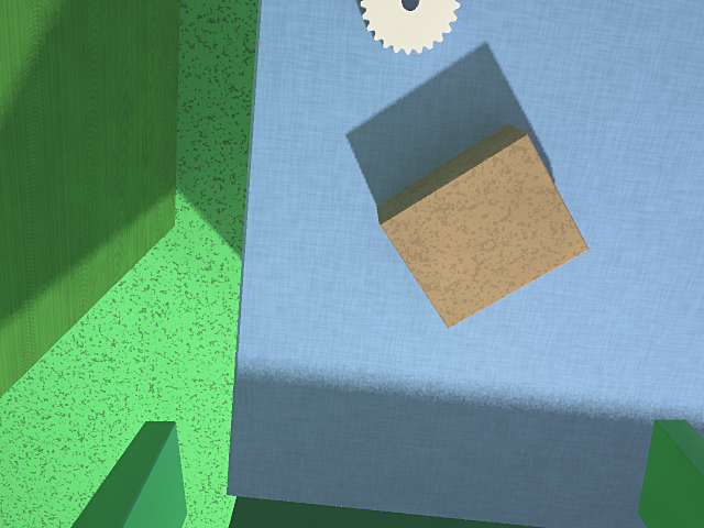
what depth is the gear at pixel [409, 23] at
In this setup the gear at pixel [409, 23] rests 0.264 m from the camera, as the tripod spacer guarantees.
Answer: 0.264 m
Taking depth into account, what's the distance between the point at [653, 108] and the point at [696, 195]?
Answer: ~0.053 m
